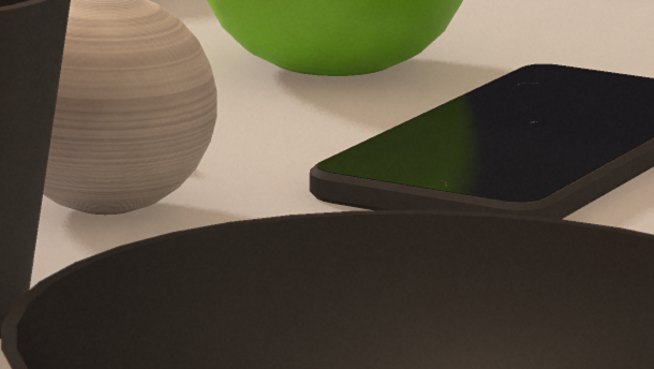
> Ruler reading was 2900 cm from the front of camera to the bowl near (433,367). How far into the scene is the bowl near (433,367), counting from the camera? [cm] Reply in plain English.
That 2900 cm doesn't fit this picture. I'd estimate 72.9 cm.
